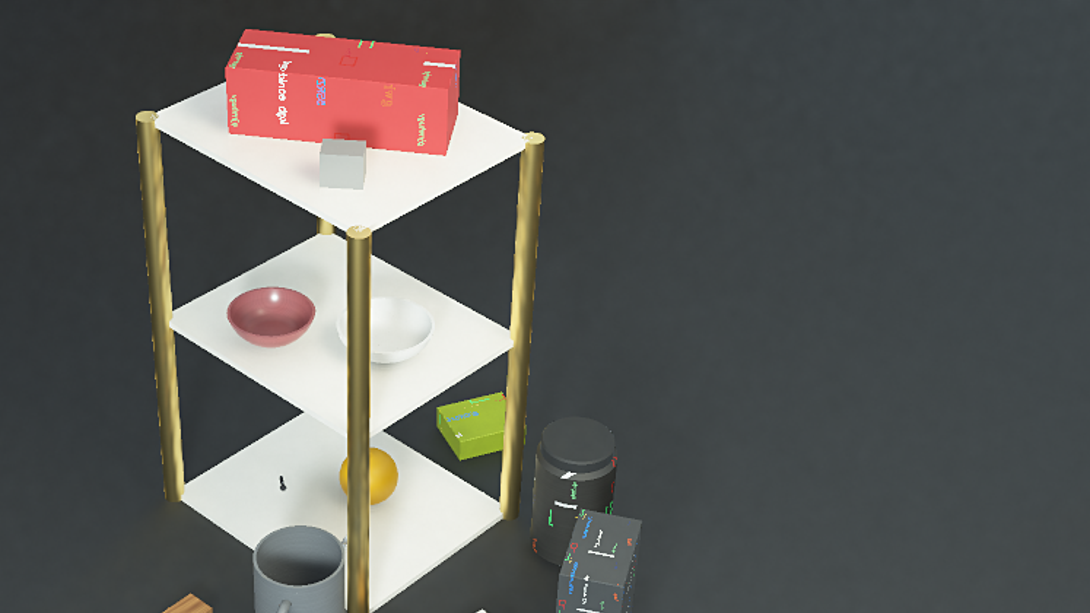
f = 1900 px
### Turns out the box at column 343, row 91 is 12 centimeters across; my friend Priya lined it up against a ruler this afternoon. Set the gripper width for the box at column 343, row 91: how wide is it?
12 centimeters

